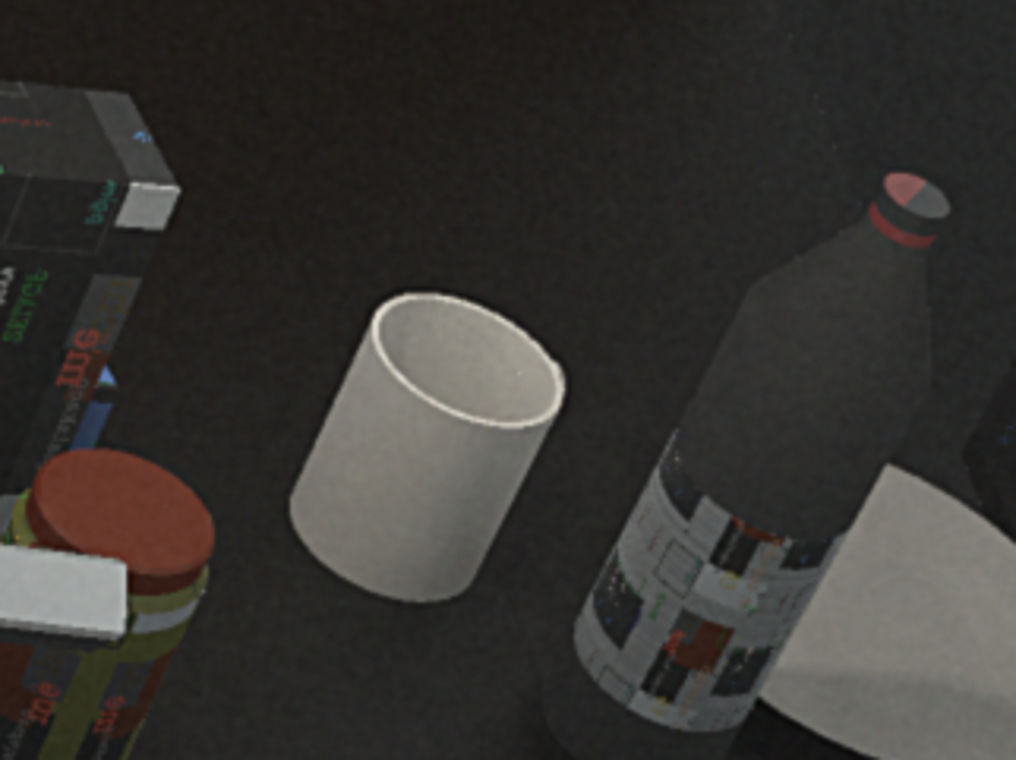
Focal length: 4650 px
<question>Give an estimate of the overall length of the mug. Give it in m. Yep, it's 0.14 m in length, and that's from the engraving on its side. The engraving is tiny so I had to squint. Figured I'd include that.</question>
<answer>0.14 m</answer>
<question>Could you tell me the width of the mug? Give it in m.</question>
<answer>0.09 m</answer>
